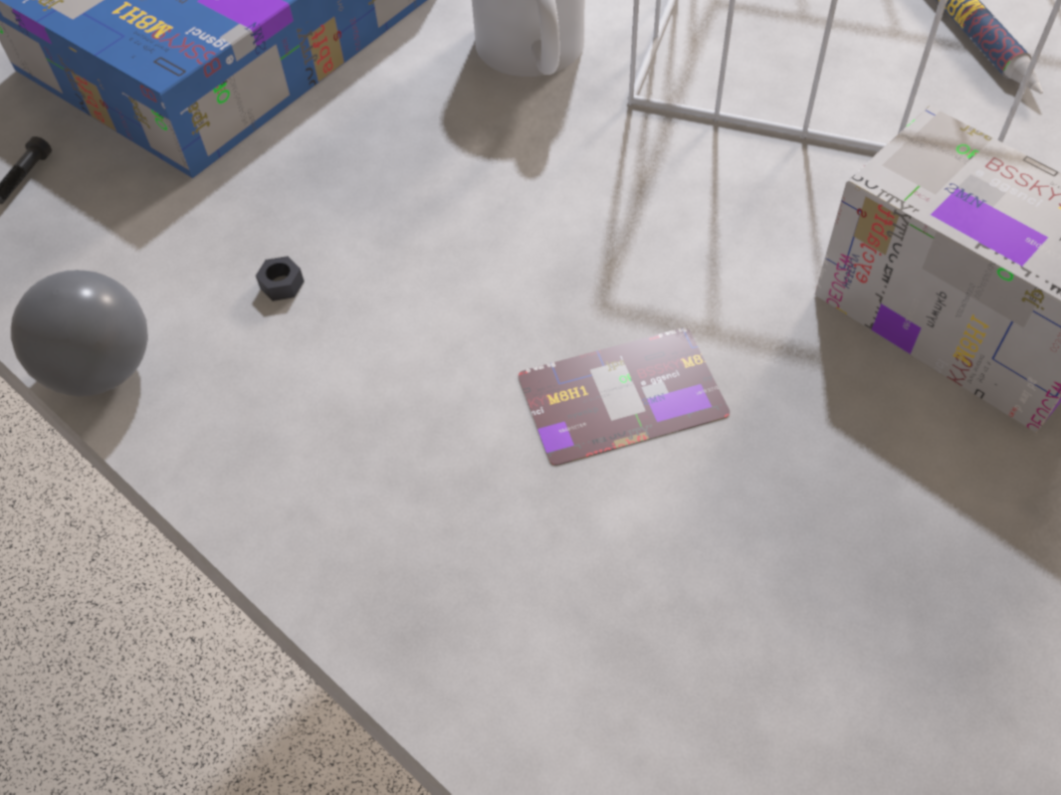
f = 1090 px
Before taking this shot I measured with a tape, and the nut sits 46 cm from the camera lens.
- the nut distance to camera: 46 cm.
